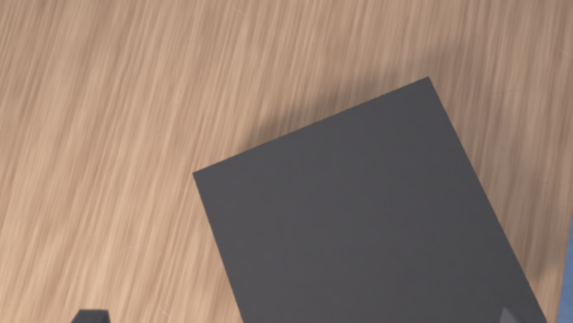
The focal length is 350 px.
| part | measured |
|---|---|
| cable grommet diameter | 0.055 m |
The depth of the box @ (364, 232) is 0.27 m.
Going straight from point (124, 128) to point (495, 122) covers 0.4 m.
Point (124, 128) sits 0.4 m from the camera.
